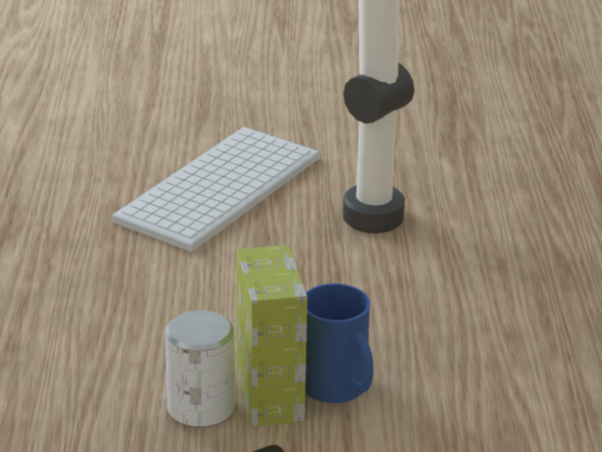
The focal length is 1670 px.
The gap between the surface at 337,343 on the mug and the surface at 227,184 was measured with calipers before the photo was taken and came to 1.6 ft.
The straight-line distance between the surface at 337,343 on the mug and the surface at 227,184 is 1.6 ft.
